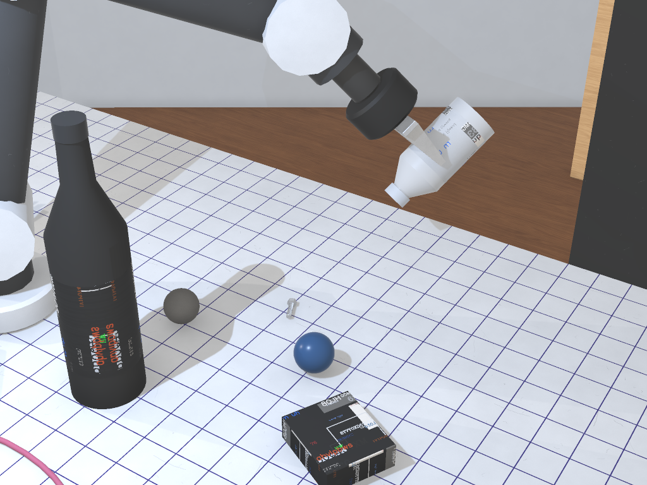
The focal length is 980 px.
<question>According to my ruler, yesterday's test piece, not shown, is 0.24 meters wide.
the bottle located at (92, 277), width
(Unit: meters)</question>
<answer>0.074 meters</answer>
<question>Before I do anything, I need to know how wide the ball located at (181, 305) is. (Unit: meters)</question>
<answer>0.039 meters</answer>
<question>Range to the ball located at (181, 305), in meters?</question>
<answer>1.059 meters</answer>
